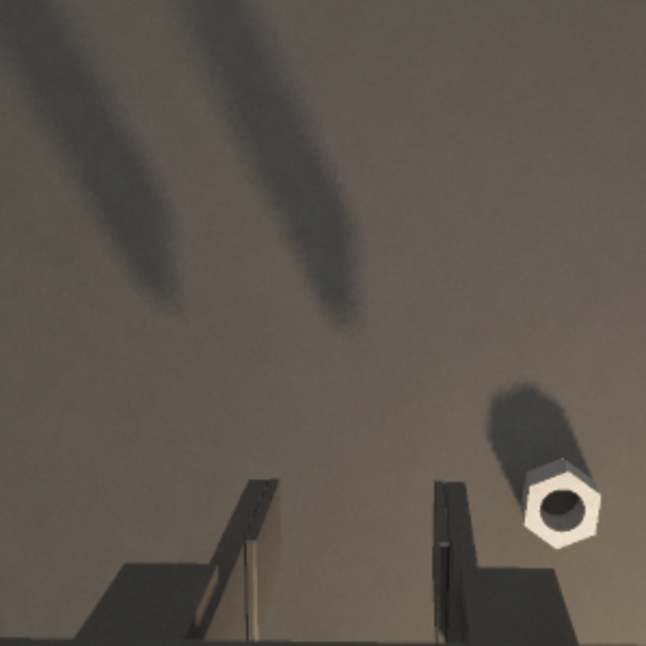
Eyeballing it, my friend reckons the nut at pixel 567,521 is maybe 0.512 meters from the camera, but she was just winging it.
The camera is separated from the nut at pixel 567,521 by 0.176 meters.
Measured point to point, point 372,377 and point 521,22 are 0.086 meters apart.
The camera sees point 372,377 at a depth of 0.181 meters.
